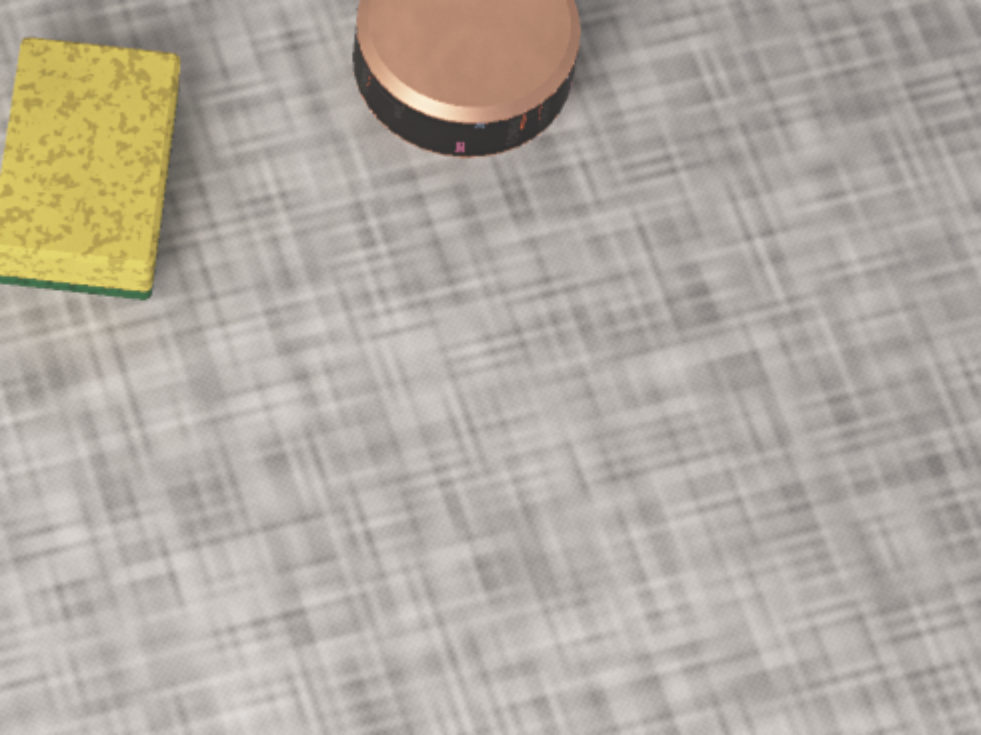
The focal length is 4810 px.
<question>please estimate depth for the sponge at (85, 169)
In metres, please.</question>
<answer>Depth: 1.8 m.</answer>
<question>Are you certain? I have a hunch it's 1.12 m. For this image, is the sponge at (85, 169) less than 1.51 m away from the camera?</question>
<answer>no</answer>
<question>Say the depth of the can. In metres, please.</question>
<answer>Roughly 1.82 m from the viewpoint.</answer>
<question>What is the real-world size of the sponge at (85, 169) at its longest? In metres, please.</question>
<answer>Approximately 0.1 m.</answer>
